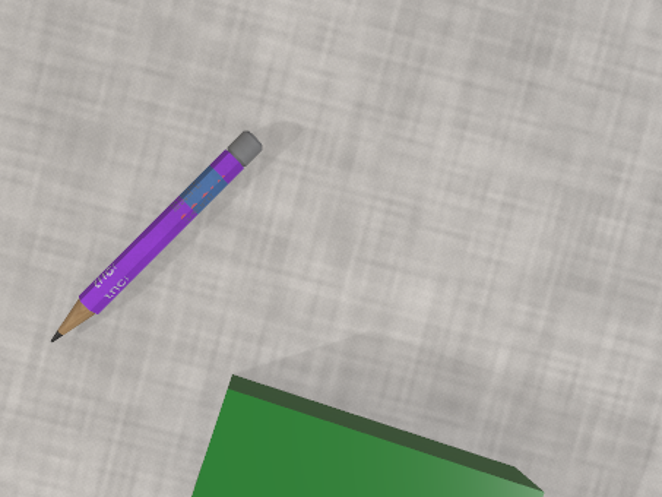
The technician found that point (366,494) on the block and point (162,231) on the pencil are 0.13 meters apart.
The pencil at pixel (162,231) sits 0.27 meters from the camera.
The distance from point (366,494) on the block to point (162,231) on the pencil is 0.13 meters.
